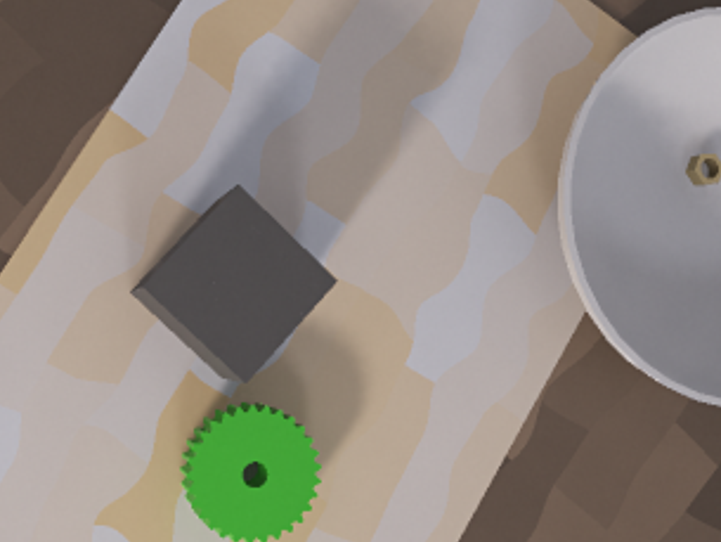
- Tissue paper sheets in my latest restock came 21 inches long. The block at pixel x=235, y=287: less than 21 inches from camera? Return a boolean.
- true
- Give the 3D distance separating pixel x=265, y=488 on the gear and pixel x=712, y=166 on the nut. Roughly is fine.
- approx. 9 inches
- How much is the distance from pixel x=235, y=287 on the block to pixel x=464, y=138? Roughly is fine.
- approx. 5 inches
